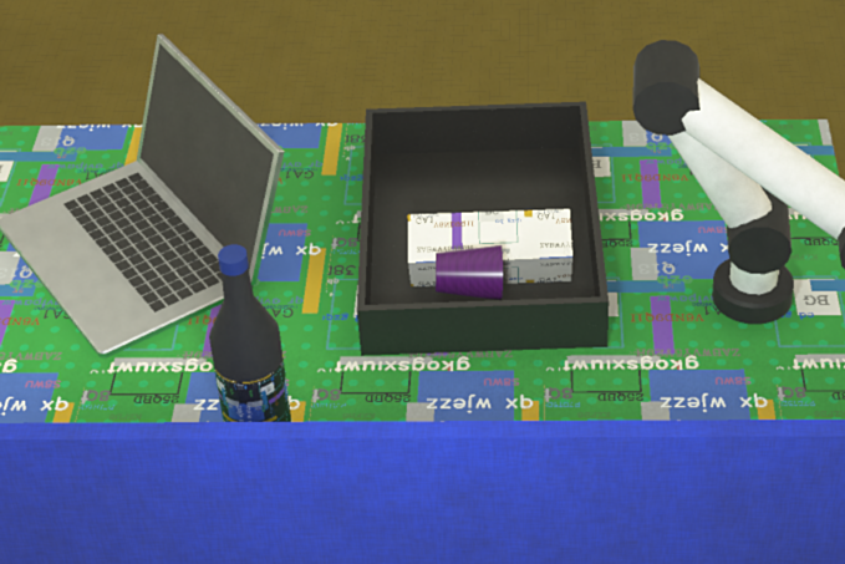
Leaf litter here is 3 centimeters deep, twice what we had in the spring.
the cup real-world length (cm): 8
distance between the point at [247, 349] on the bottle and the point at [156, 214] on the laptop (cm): 51
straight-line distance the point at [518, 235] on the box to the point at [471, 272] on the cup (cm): 10
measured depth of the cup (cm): 215
